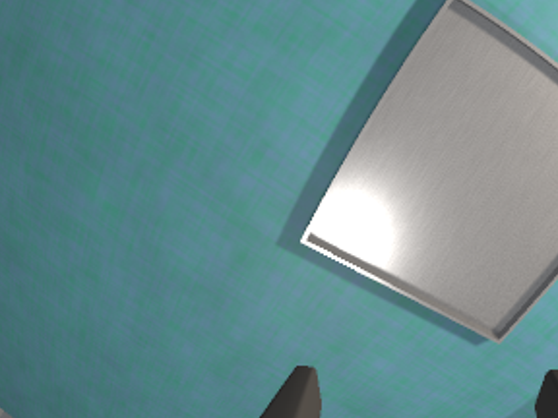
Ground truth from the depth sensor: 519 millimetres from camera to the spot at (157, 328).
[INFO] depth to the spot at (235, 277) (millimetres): 457
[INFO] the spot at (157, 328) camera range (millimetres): 519
